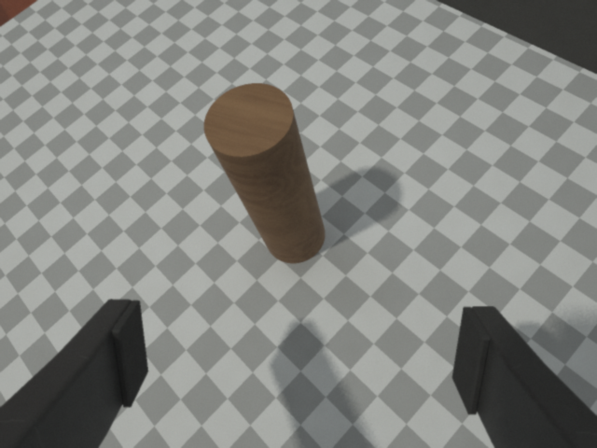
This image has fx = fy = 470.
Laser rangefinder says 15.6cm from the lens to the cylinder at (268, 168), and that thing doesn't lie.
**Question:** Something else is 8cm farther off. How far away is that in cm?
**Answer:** 23.6cm.

